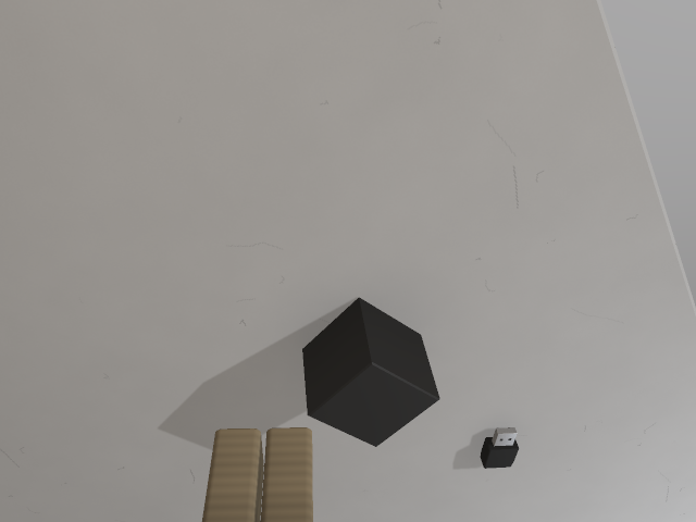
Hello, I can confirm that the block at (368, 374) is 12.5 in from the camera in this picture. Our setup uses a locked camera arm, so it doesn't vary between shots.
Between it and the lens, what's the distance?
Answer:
No need to estimate: it's 12.5 in.
